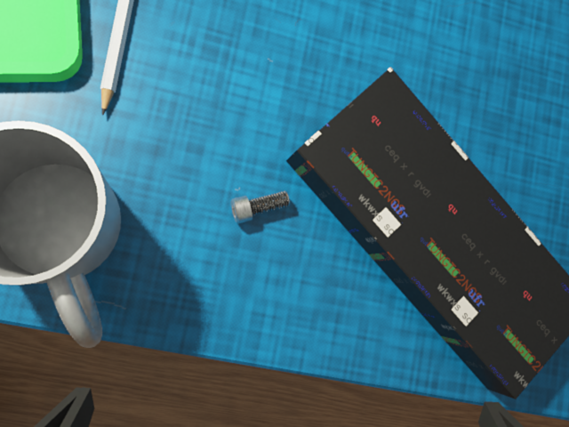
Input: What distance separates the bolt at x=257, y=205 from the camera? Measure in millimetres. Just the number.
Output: 324
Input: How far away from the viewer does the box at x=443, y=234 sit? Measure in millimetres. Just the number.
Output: 326
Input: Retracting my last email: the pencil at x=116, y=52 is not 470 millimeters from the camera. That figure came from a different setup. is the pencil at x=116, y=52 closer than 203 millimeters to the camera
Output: No
